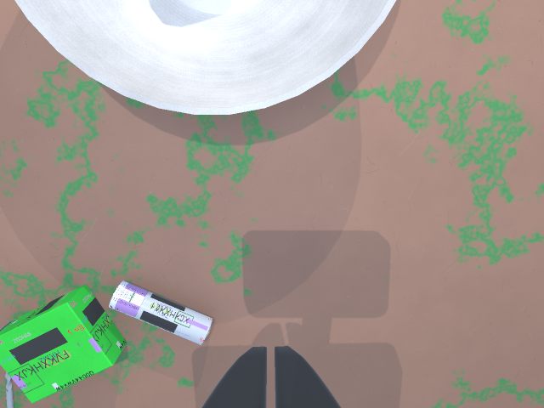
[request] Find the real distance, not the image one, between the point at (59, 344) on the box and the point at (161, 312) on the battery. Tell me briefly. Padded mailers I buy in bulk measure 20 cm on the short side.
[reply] About 6.4 cm, straight-line.
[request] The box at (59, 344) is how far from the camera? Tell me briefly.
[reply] Roughly 22.5 cm.
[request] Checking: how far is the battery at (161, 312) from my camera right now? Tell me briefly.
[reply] 23.2 cm from the camera.
